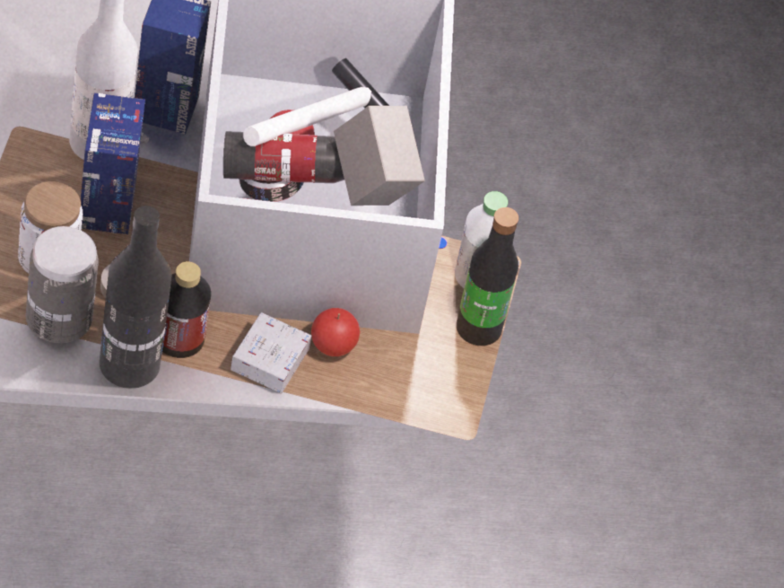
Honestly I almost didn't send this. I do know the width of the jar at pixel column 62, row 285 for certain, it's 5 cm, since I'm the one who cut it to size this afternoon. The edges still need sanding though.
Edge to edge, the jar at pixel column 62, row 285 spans 5 cm.
